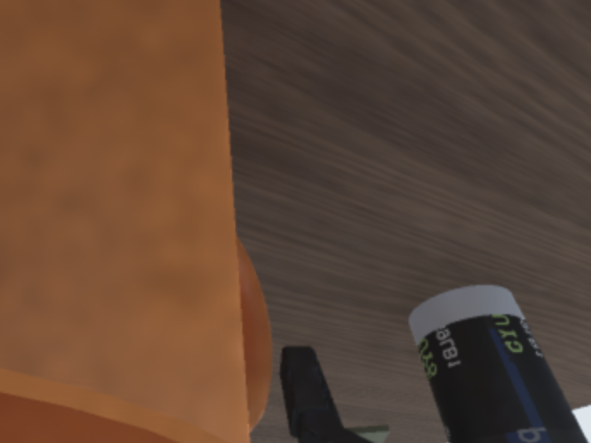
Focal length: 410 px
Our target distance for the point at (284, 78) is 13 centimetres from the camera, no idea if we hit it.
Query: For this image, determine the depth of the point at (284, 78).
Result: 10.9 centimetres
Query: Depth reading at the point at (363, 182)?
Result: 14.1 centimetres
